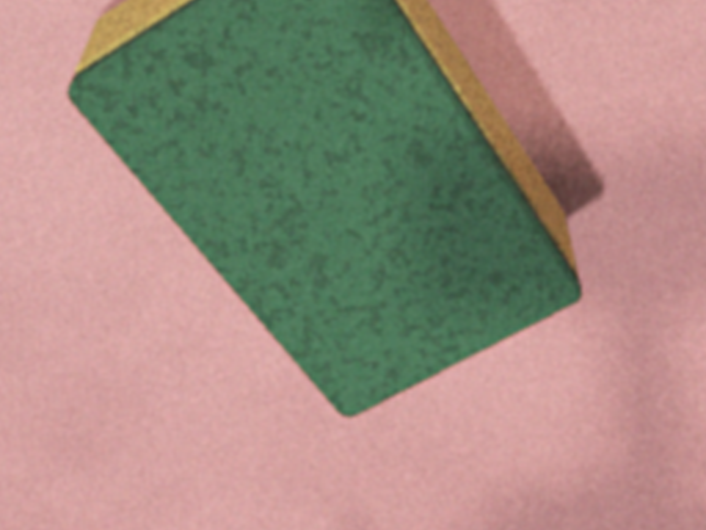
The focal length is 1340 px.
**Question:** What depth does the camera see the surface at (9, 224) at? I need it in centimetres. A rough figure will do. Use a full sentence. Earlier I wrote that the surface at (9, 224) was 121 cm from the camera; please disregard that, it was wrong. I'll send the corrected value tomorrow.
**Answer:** Seen from the camera, the surface at (9, 224) lies at a depth of 30 cm.

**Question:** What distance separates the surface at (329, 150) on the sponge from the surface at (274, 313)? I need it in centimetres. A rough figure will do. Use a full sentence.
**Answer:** From the surface at (329, 150) on the sponge to the surface at (274, 313) it is 4 cm.

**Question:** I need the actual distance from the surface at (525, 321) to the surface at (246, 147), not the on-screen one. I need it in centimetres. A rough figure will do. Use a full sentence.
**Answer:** The direct distance between the surface at (525, 321) and the surface at (246, 147) works out to 7 cm.

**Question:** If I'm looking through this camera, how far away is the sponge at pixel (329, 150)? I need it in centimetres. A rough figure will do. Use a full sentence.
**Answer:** Seen from the camera, the sponge at pixel (329, 150) lies at a depth of 25 cm.

